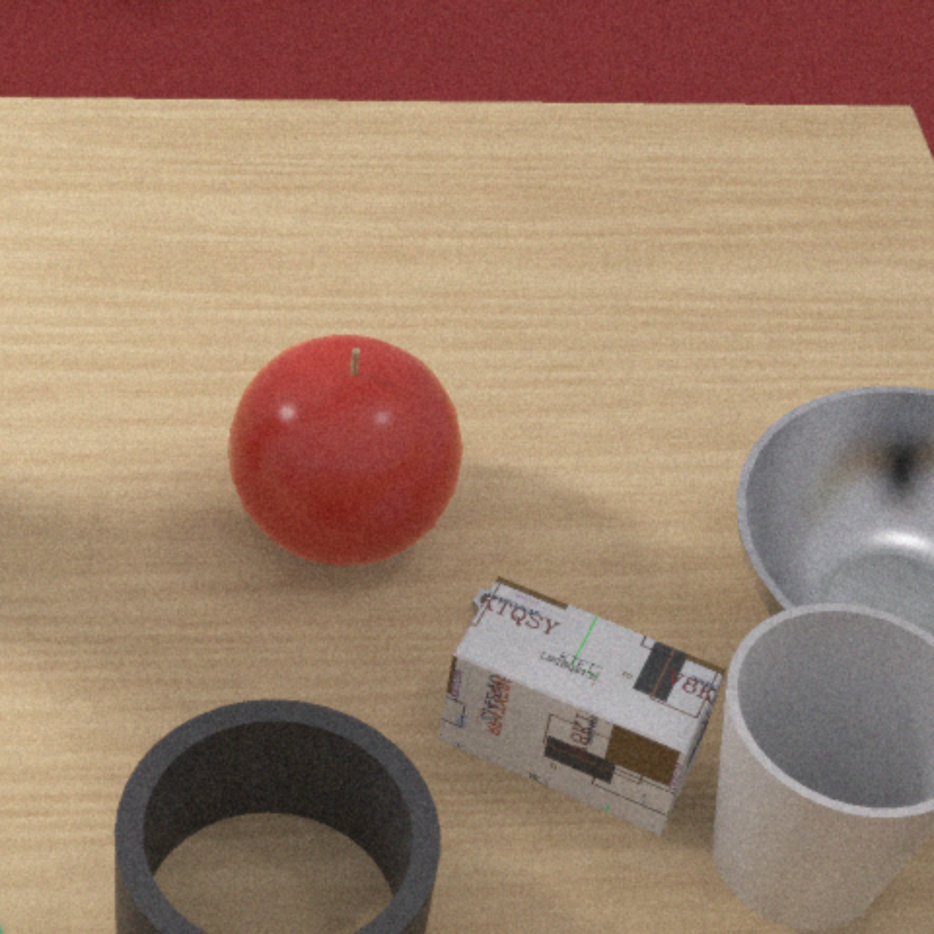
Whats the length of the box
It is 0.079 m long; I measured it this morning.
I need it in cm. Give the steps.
Actual span = 7.9 cm (as stated)
So the length is 7.9 cm.
